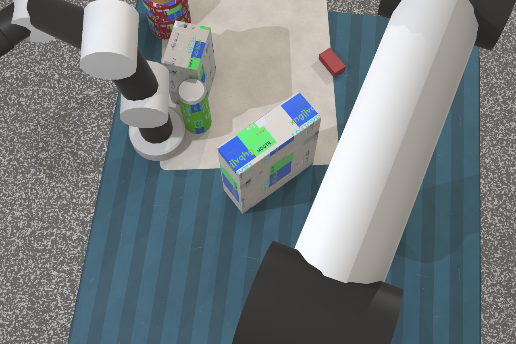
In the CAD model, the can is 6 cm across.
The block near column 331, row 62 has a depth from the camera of 161 cm.
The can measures 6 cm across.
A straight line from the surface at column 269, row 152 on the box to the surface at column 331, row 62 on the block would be 41 cm long.
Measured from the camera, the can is 143 cm away.
